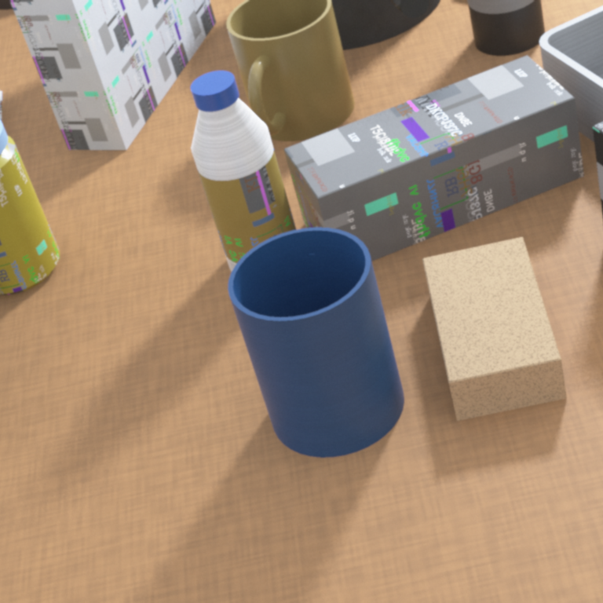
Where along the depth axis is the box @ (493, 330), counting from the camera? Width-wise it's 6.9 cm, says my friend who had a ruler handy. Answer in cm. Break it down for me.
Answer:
Physical size ≈ 6.9 cm, as given
Edge pixels: (439, 340), (547, 316)
Size in pixels = √((547 - 439)² + (340 - 316)²) = 111 px
Focal length ≈ 1410 px
Depth = focal length × physical size / size in pixels = 1410 × 6.9 / 111 = 87.6 cm
